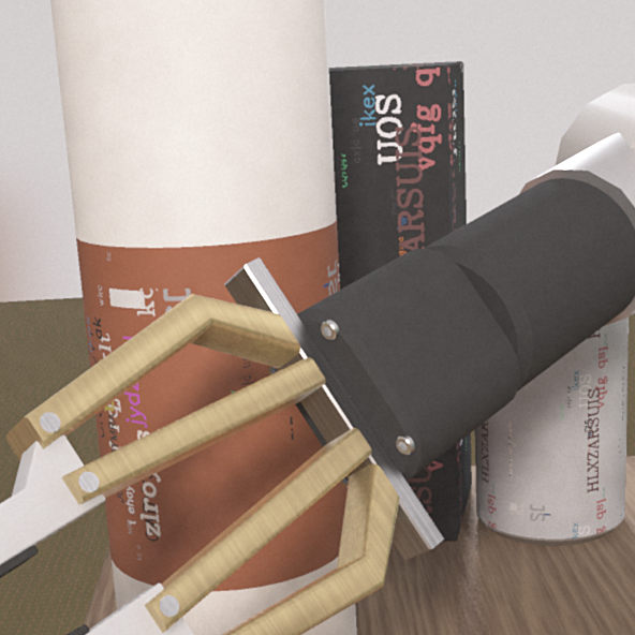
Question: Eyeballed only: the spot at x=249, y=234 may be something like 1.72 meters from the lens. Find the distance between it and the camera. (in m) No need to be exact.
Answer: About 0.37 meters.

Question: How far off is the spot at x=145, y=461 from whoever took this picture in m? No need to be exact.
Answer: About 0.26 meters.

